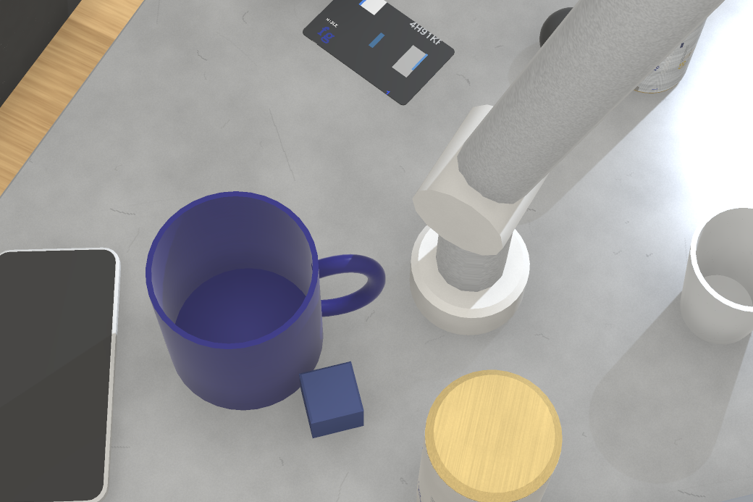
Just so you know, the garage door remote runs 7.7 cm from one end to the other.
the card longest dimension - 8.4 cm
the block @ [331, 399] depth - 76.8 cm
